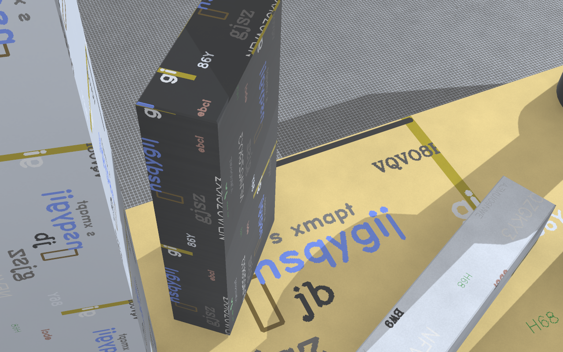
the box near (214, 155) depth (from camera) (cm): 30
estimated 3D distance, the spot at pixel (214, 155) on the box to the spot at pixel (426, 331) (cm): 17
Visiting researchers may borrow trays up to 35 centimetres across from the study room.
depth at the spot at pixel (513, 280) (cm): 46
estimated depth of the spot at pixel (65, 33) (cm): 19
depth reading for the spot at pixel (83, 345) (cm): 30
